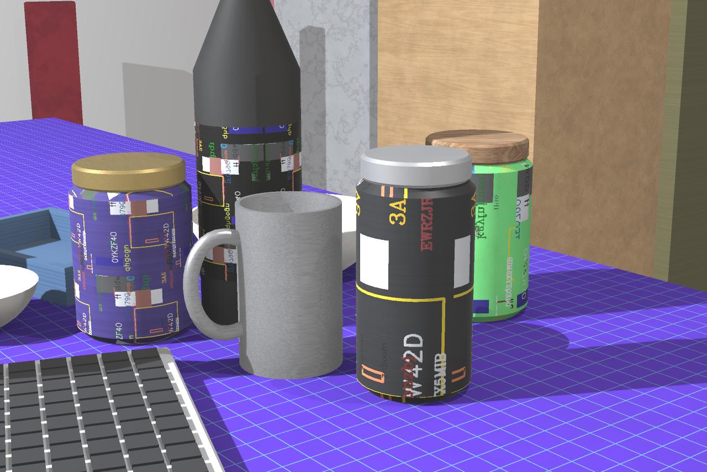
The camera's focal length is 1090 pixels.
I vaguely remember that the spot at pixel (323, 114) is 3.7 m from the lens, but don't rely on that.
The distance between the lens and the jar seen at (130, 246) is 0.741 m.
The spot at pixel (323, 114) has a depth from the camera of 4.426 m.
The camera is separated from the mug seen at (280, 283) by 0.683 m.
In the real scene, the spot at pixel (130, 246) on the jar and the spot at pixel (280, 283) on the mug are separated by 0.123 m, point to point.
